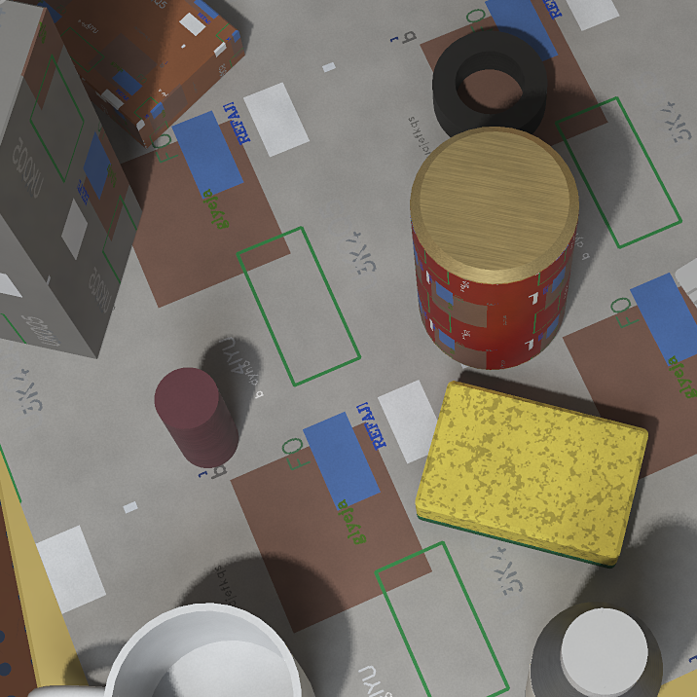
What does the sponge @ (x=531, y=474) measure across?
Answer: The sponge @ (x=531, y=474) measures 61 mm across.
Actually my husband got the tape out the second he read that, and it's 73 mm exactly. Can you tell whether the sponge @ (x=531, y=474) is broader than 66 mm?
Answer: Yes
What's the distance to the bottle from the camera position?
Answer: The distance from the camera to the bottle is 760 mm.
